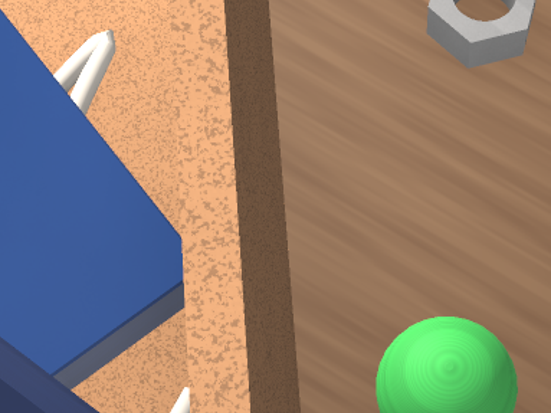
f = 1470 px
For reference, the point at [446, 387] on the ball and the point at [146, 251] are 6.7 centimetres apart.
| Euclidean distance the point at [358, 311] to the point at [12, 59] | 9.4 centimetres. |
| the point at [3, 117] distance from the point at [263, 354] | 13.1 centimetres. |
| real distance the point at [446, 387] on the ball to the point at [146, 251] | 6.7 centimetres. |
